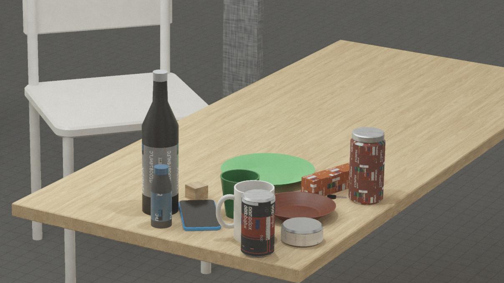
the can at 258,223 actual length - 0.13 m
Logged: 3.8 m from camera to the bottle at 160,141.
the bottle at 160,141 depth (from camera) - 3.8 m
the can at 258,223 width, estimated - 0.06 m
